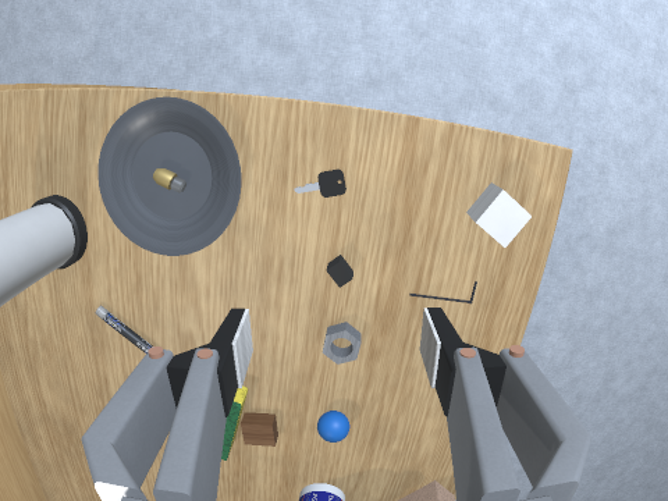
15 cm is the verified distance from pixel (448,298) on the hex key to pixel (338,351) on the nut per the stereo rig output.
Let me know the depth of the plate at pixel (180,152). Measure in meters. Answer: 0.473
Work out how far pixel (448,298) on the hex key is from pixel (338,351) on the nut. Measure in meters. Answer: 0.15
